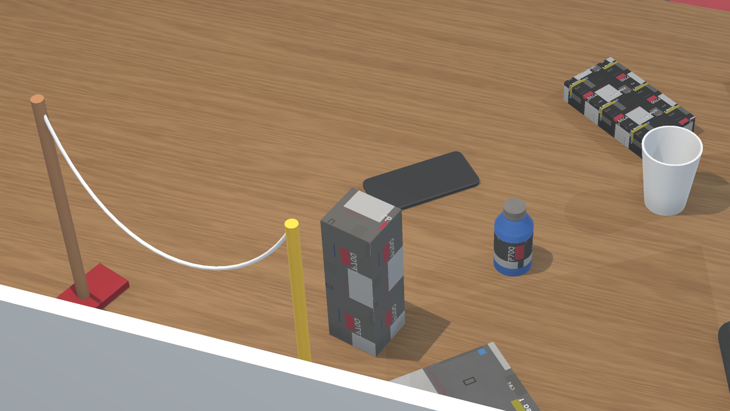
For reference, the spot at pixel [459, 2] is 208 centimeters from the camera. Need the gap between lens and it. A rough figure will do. 208 centimeters
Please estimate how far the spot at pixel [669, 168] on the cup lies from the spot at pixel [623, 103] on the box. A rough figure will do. 18 centimeters
